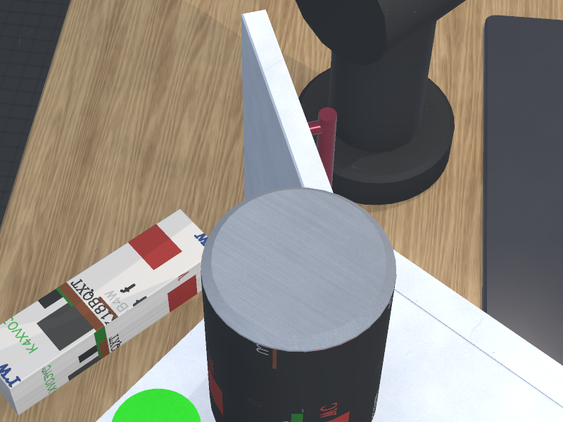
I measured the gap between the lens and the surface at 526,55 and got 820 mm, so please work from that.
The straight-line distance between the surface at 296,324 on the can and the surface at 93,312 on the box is 329 mm.
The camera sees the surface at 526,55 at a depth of 820 mm.
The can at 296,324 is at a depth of 369 mm.
